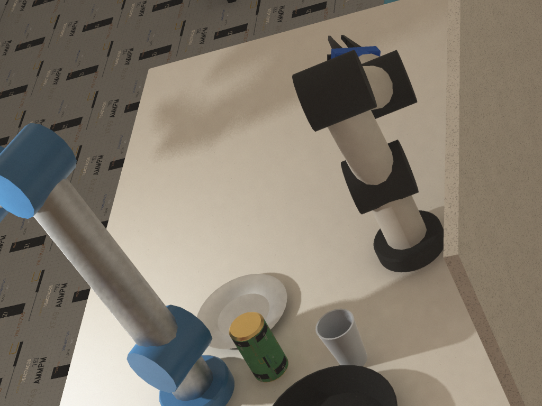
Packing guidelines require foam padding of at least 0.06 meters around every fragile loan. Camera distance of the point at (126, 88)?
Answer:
It's roughly 5.19 meters from the lens.
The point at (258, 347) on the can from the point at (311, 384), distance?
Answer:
They're about 0.11 meters apart.
